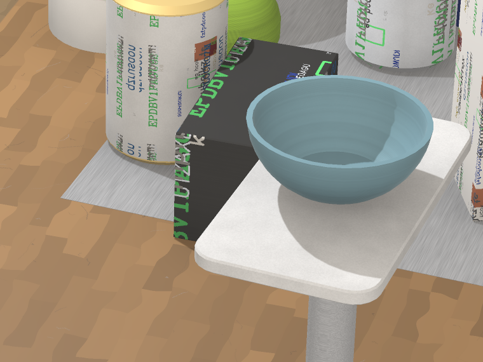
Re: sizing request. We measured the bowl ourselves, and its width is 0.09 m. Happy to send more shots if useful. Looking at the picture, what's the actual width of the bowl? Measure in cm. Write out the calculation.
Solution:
True size = 9.0 cm (from the question)
There's nothing to calculate: the width is 9.0 cm.
